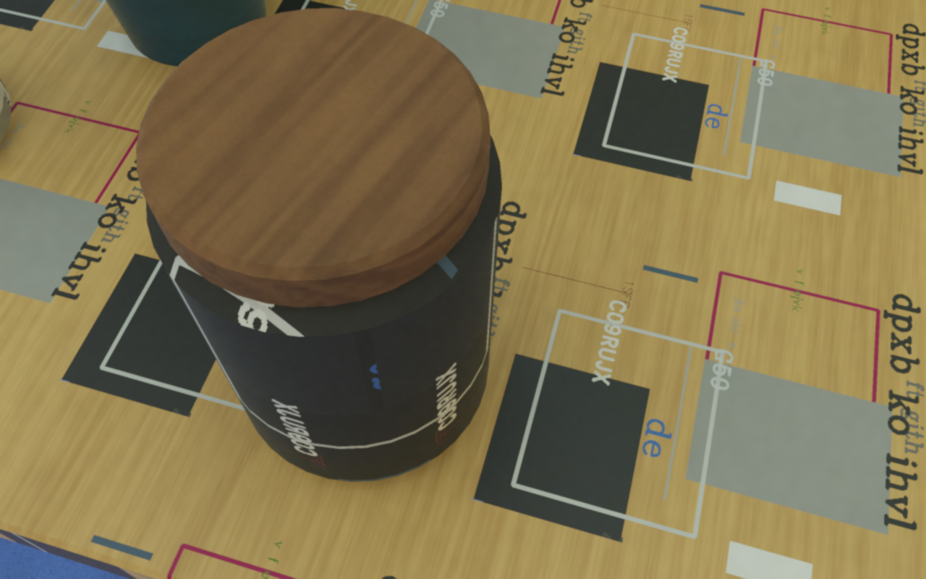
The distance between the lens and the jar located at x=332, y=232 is 17.5 cm.
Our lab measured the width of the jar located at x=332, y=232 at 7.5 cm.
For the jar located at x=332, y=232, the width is 7.5 cm.
